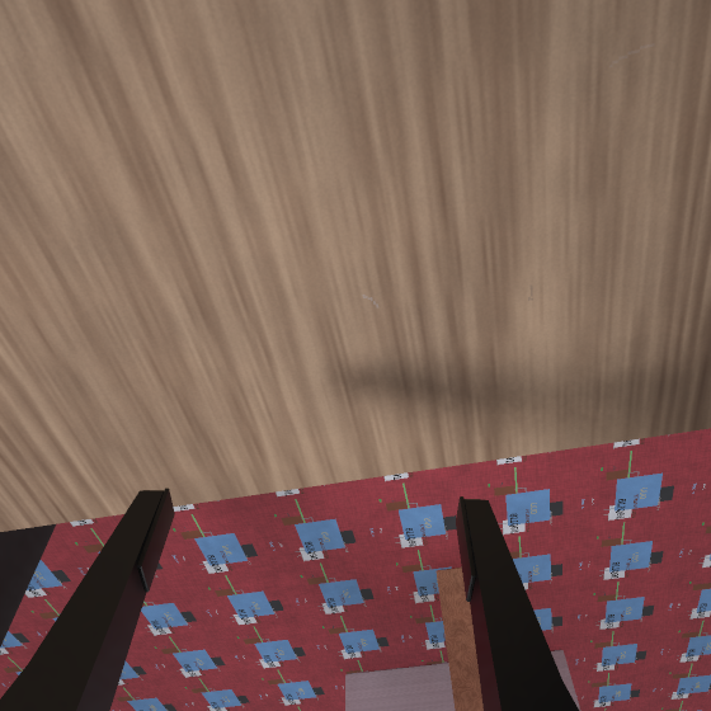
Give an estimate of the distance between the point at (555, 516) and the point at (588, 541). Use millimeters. 118 mm or so.
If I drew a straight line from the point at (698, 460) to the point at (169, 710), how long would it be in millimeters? Estimated: 1495 mm.
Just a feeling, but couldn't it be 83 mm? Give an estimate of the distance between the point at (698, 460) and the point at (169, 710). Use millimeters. Around 1495 mm.
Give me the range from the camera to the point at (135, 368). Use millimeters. Roughly 189 mm.
